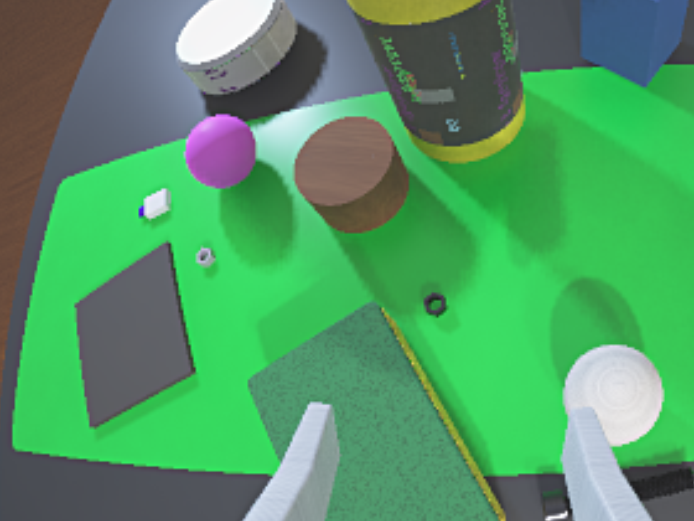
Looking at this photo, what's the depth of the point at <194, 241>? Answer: 315 mm.
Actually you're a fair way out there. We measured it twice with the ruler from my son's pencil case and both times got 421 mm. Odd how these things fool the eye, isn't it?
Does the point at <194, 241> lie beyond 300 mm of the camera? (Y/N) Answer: Y.
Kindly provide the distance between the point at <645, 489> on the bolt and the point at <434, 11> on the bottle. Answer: I get 268 mm.
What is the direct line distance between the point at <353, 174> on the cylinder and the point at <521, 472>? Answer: It comes to 207 mm.
